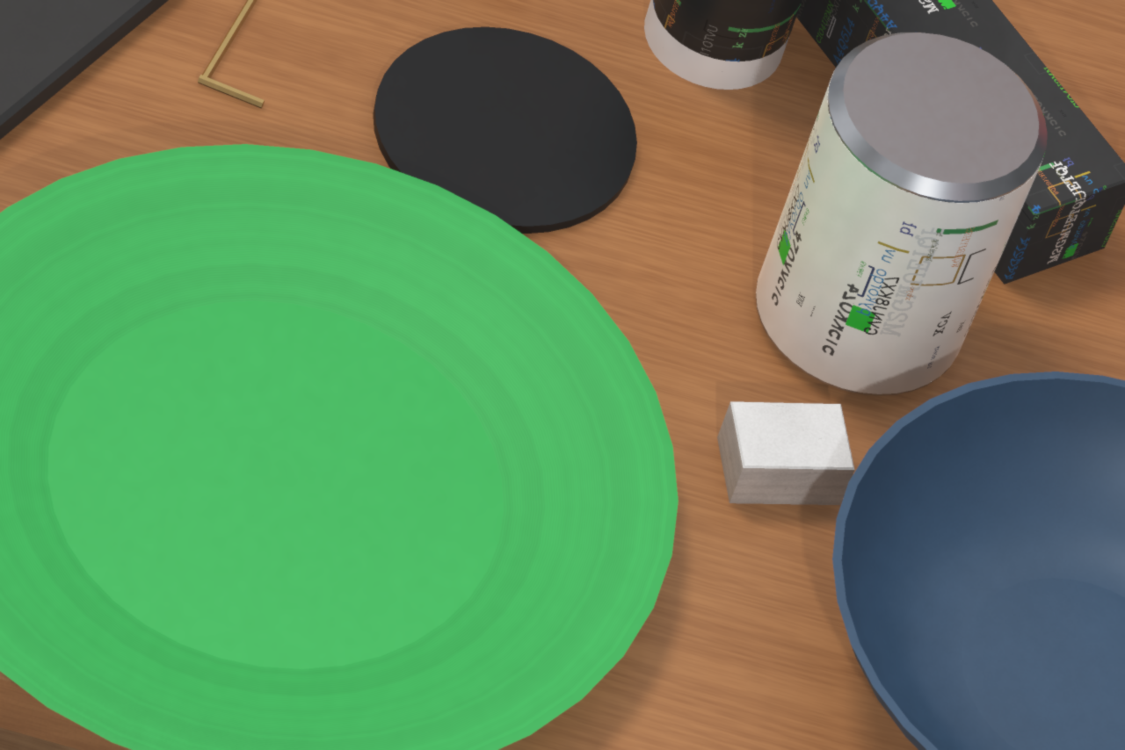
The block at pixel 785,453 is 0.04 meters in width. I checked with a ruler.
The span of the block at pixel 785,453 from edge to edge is 0.04 meters.
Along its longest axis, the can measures 0.12 meters.
